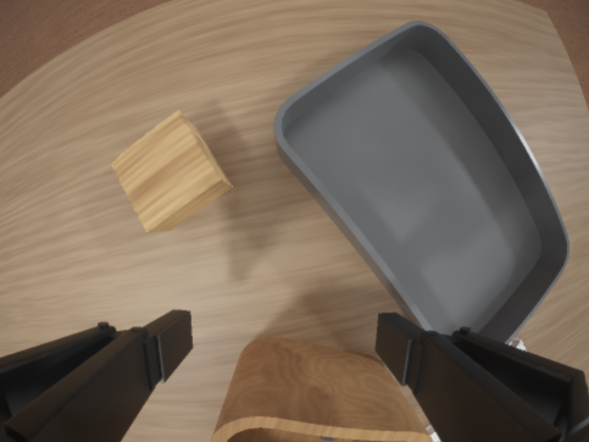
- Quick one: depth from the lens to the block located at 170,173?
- 137 mm
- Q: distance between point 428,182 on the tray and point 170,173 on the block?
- 158 mm
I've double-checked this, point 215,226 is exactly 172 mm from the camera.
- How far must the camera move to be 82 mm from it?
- 90 mm
